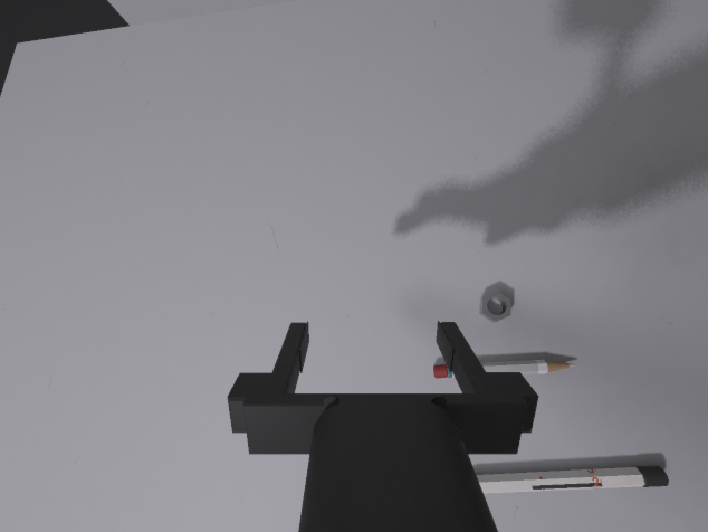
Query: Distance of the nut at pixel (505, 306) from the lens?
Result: about 9.4 in
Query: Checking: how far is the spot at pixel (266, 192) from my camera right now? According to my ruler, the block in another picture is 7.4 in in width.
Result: about 12 in
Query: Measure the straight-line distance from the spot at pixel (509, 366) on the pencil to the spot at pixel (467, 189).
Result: about 5.5 in
